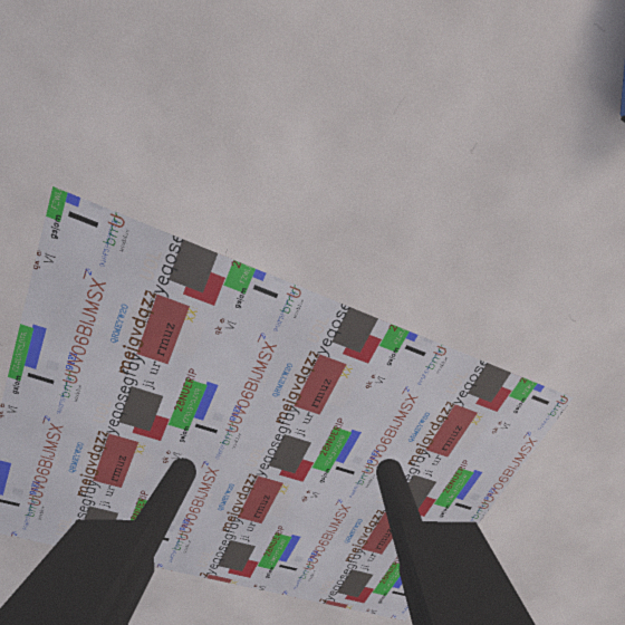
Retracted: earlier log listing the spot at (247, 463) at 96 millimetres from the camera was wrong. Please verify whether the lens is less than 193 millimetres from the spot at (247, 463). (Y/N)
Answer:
N
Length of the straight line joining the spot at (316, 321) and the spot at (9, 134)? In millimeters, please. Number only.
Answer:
156
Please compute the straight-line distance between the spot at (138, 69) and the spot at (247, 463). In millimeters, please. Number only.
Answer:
204
